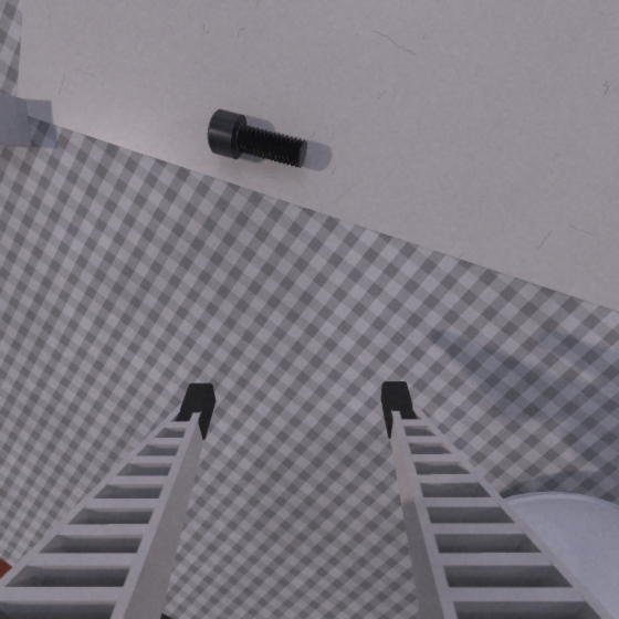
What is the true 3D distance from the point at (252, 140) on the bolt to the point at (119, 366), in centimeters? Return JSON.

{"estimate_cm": 19.6}

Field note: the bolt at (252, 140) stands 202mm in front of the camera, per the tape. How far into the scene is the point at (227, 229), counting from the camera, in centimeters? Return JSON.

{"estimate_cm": 23.5}

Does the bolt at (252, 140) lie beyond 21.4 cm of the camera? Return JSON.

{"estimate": false}

